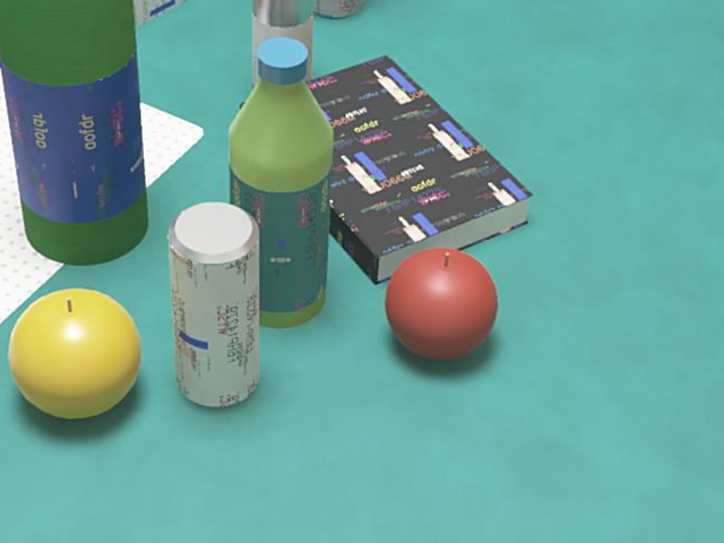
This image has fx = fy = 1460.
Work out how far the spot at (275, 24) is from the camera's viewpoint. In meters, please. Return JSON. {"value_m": 1.096}
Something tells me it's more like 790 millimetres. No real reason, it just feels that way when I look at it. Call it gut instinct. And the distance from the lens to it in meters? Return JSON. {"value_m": 1.096}
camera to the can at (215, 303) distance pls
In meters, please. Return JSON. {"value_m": 0.859}
